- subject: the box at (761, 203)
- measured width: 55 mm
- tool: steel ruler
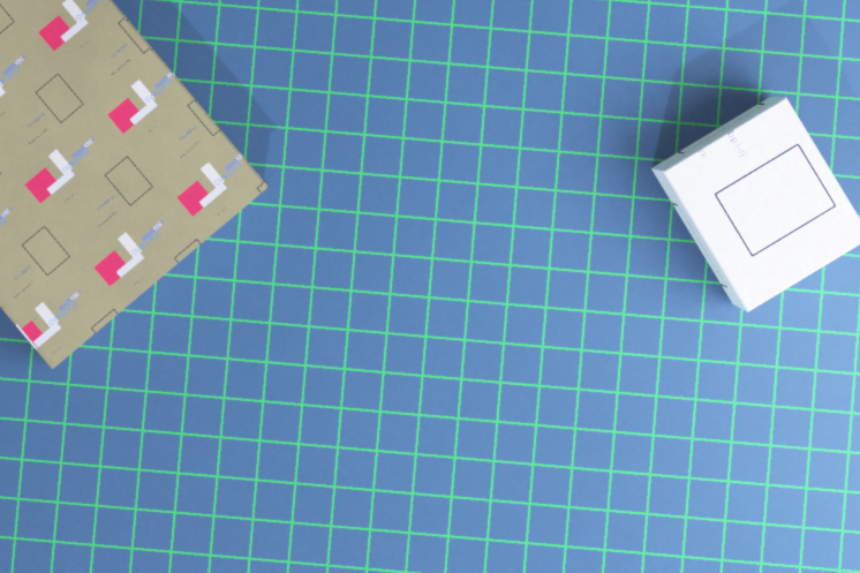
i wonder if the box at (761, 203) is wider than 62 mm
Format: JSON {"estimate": false}
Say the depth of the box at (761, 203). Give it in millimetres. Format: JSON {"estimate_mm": 871}
